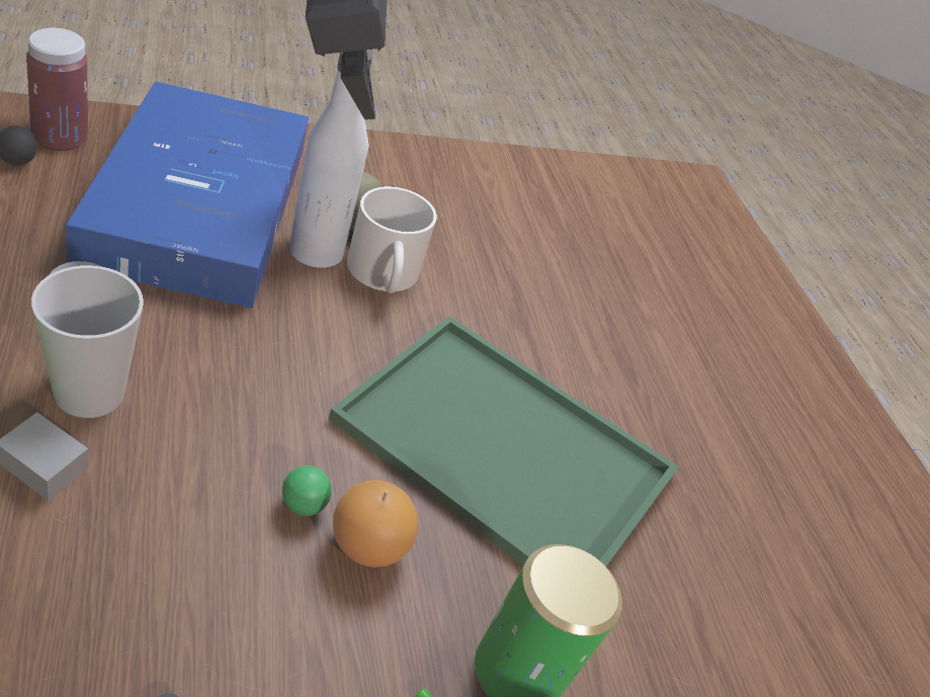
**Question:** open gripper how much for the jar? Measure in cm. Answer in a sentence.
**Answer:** Measured across, the jar comes to 6.2 centimetres.

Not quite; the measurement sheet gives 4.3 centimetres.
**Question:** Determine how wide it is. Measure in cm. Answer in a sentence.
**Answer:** For the jar, the width is 4.3 centimetres.

